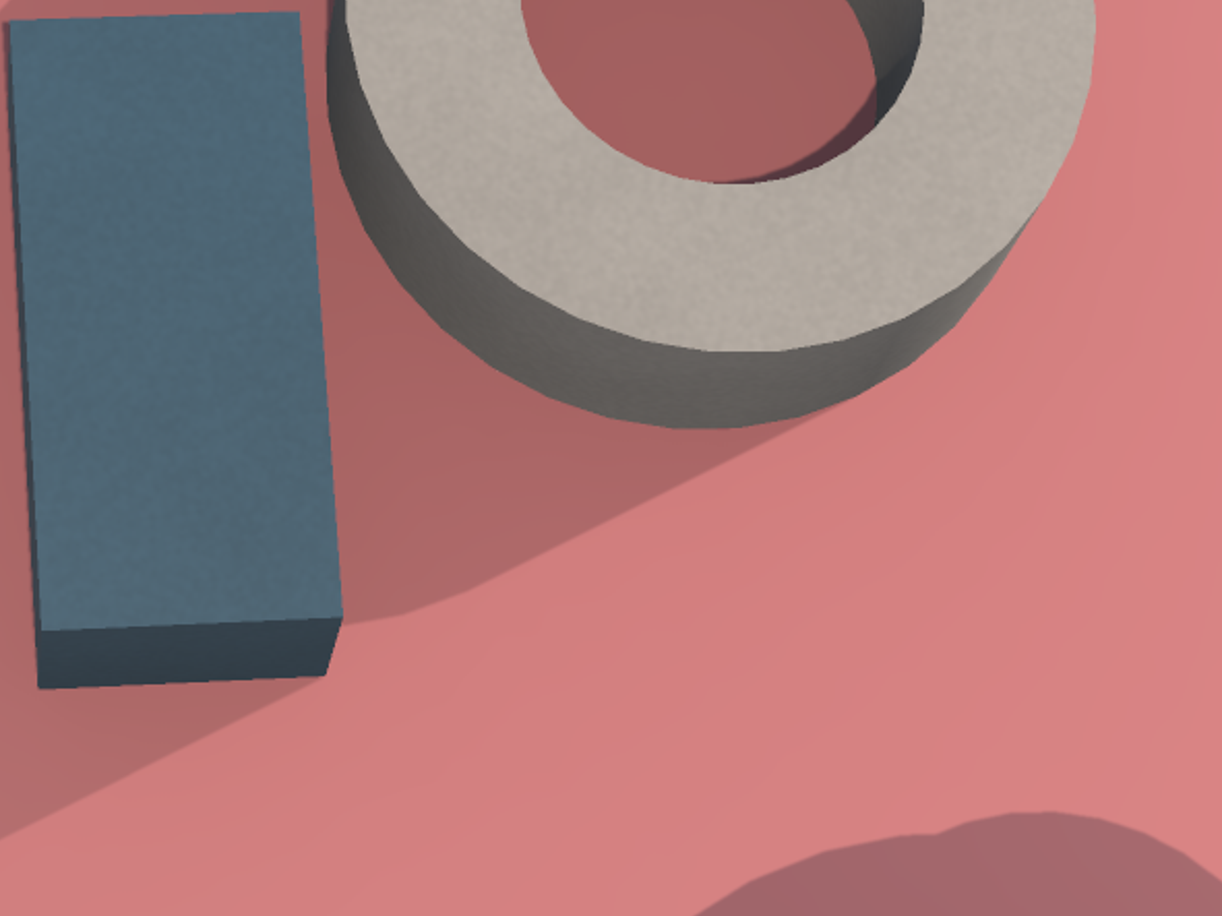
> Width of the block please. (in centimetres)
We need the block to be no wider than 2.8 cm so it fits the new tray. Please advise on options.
2.3
